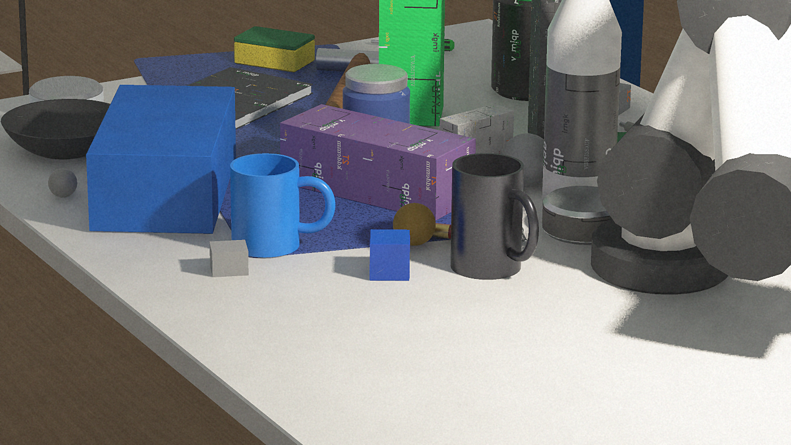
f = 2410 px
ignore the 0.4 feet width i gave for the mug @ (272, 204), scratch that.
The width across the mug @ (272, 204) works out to 0.3 feet.
